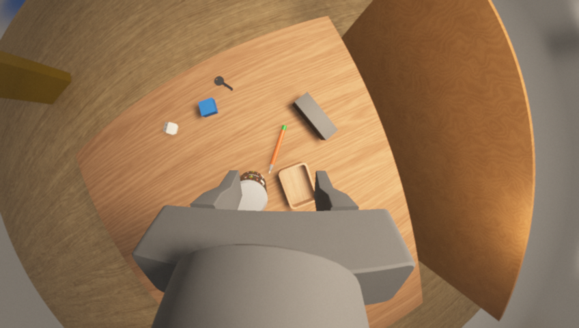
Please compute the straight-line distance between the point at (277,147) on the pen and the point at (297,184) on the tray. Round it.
They're about 10 centimeters apart.
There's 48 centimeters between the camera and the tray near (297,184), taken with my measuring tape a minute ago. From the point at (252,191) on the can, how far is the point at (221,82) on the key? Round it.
Straight line: 27 centimeters.
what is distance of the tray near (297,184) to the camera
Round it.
That's 48 centimeters.
